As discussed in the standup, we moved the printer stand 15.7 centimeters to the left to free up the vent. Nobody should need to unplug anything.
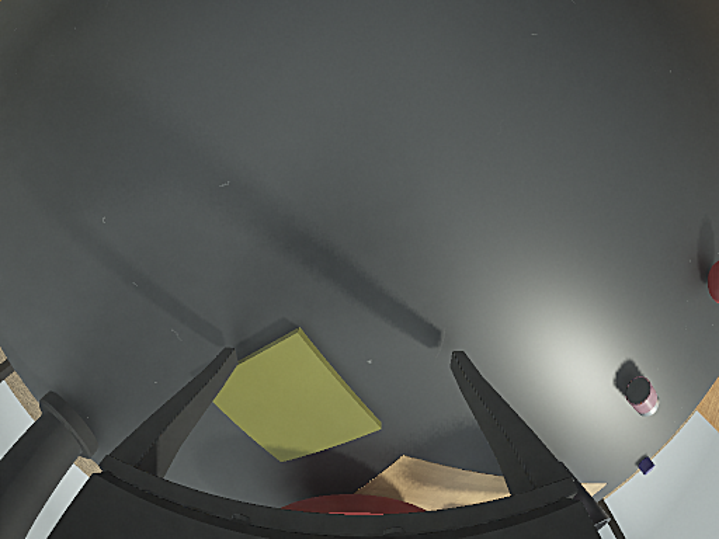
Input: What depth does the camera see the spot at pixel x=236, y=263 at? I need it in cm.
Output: 12.3 centimeters
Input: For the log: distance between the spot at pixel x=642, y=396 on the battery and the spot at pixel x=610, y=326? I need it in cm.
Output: 9.3 centimeters
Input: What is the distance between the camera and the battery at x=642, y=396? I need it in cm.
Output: 13.6 centimeters
